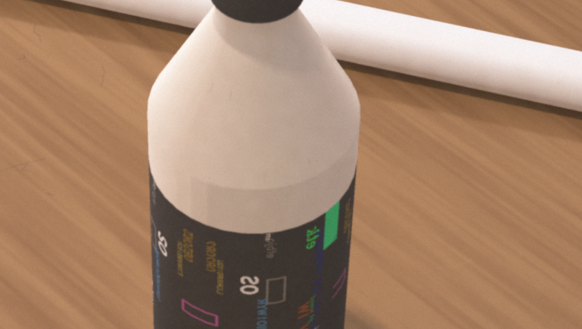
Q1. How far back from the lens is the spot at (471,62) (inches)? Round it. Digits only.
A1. 36

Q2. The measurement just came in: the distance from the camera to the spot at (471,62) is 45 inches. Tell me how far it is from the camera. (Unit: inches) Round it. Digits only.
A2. 45

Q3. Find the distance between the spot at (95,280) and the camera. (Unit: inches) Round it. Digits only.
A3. 42

